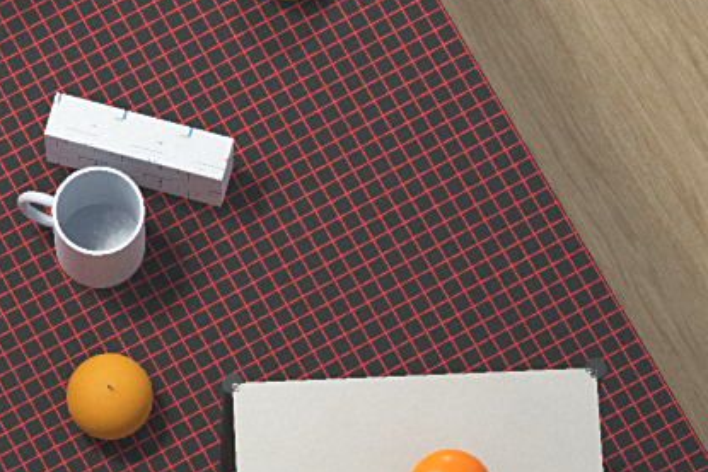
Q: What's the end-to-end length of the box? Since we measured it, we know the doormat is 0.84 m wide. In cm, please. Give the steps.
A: Depth: about 446.6 cm
Opposite edges: (48, 125), (230, 173)
Size in the image = sqrt((230 - 48)^2 + (173 - 125)^2) = 188 px
Focal length: about 4900 px
Real size = depth * size in the image / focal length = 446.6 * 188 / 4900 = 17.1 cm
